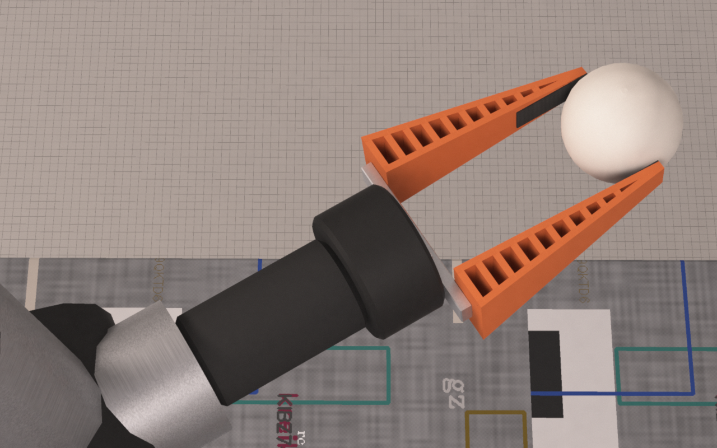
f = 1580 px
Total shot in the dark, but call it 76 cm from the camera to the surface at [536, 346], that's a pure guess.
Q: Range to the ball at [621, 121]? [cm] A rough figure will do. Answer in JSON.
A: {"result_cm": 71}
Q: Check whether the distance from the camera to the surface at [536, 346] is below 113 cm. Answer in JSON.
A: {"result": true}
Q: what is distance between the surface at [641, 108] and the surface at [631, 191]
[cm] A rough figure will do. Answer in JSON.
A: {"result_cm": 4}
